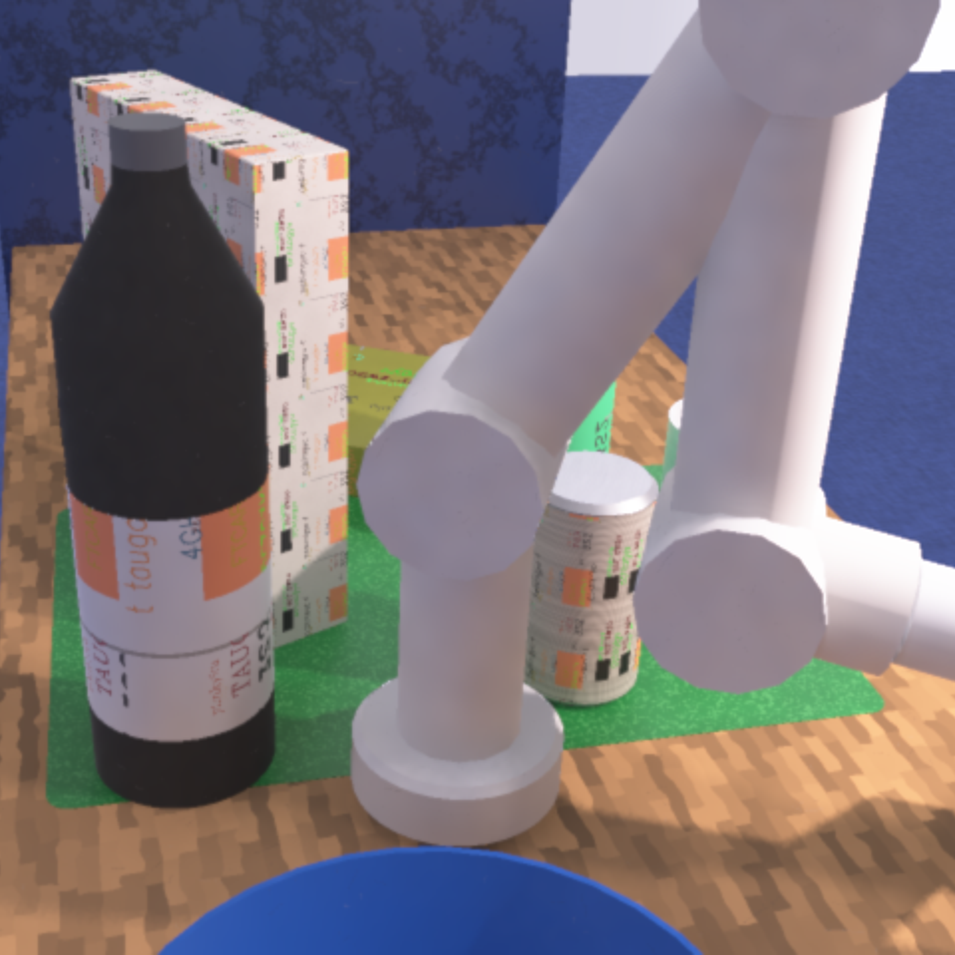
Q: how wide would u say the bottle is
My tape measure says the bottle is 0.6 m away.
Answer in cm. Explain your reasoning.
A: Depth = 60.0 cm (given)
Endpoints: (67, 464), (267, 455)
Size in pixels = sqrt((267 - 67)^2 + (464 - 455)^2) = 200 px
Focal length: about 1410 px
Physical size = depth * size in pixels / focal length = 60.0 * 200 / 1410 = 8.5 cm
